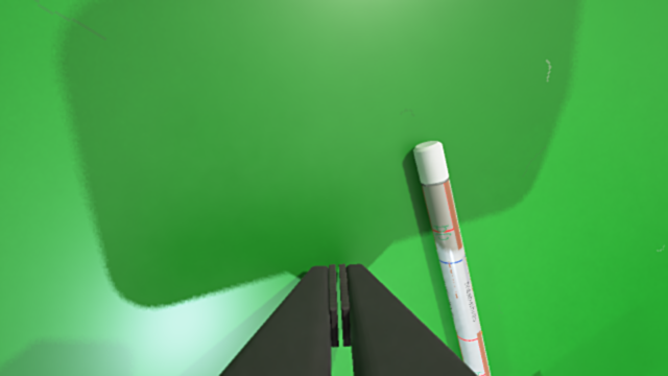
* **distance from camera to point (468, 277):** 119 mm
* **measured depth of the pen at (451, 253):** 115 mm
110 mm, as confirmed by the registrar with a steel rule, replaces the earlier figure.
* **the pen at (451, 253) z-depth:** 110 mm
